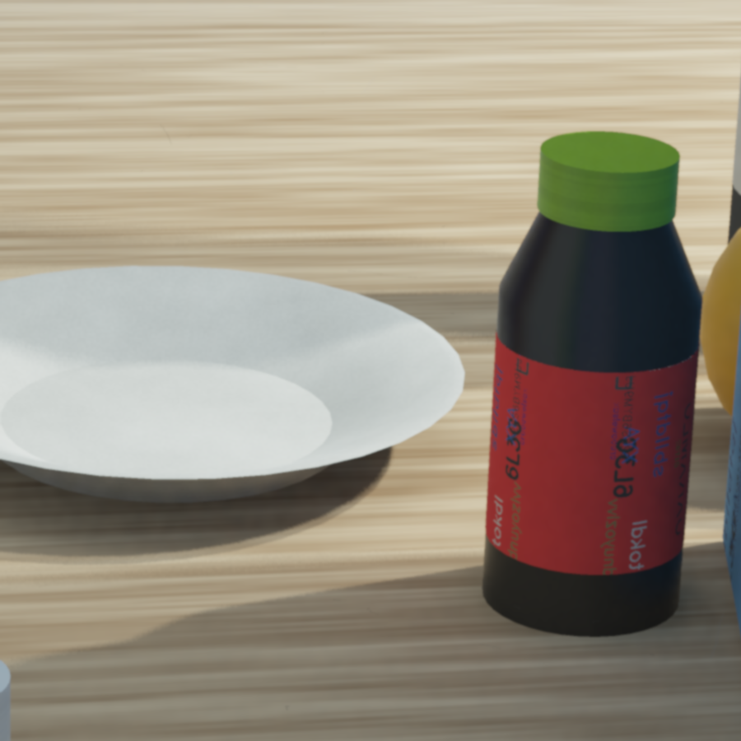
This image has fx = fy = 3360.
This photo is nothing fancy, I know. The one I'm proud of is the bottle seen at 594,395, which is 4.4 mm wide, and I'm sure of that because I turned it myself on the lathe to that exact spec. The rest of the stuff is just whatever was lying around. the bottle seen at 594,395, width About 4.4 centimeters, going by the photo. Is 4.4 mm a typo?
